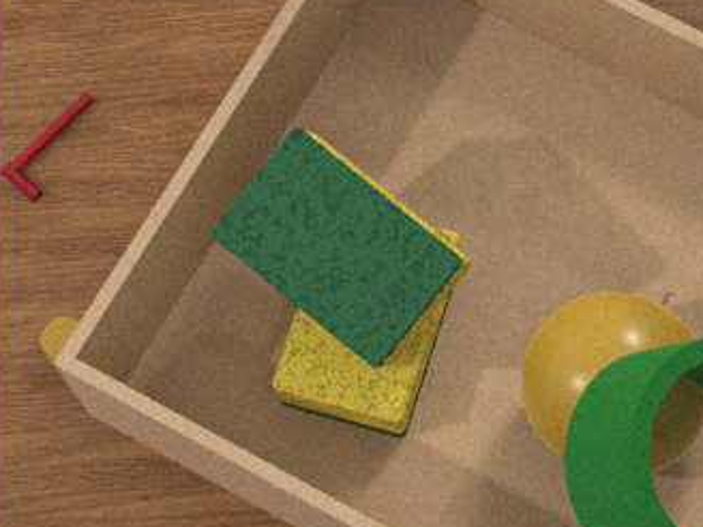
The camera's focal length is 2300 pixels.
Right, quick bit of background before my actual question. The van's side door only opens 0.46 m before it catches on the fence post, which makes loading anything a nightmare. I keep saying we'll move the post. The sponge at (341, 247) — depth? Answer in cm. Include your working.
Actual span ≈ 6.0 cm
Opposite edges: (296, 303), (386, 191)
Span in the image = √((386 - 296)² + (303 - 191)²) = 144 px
Distance from the camera = focal length · actual span / span in the image = 2300 · 6.0 / 144 = 95.8 cm
